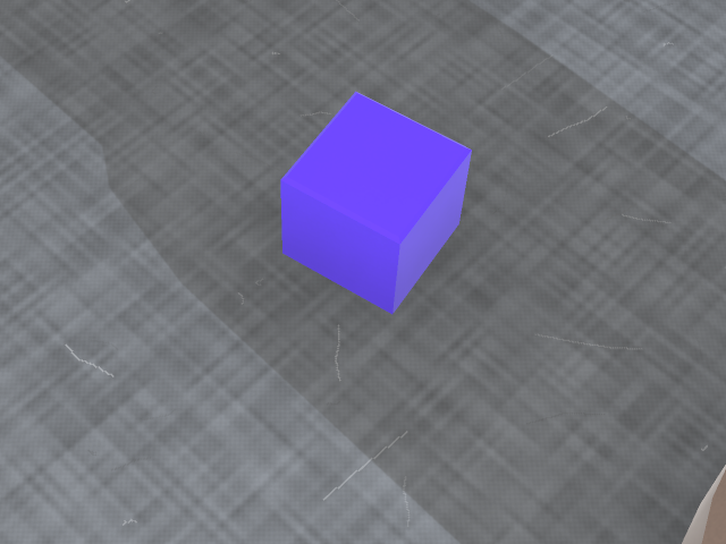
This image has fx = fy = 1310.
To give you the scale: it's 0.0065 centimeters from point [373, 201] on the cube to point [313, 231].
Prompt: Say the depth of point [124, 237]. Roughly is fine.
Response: 33 centimeters

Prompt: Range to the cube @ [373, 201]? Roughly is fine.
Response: 30 centimeters

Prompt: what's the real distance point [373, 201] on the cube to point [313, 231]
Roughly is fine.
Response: I think there's been a mix-up: it looks like 2 centimeters, not 0.0065 centimeters.

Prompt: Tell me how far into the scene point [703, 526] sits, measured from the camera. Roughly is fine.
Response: 26 centimeters

